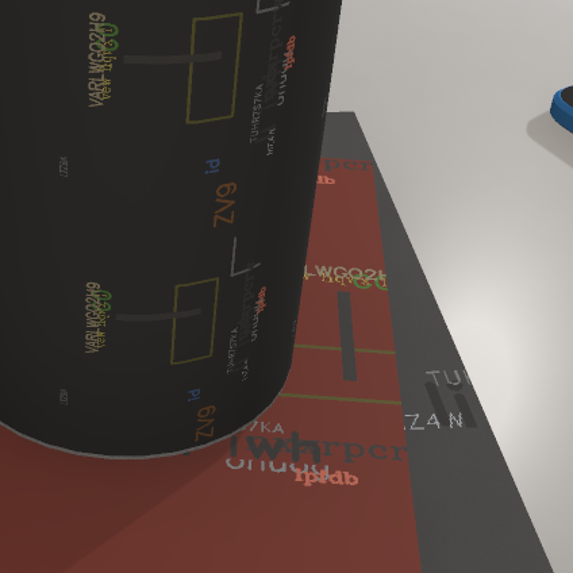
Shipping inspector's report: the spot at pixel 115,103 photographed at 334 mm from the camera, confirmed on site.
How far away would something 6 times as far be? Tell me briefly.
It works out to 2004 mm.
